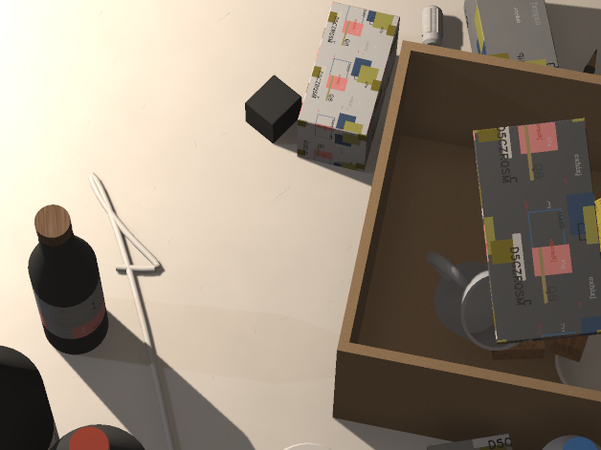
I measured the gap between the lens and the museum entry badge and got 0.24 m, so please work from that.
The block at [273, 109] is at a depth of 2.06 m.
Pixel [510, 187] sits 1.88 m from the camera.
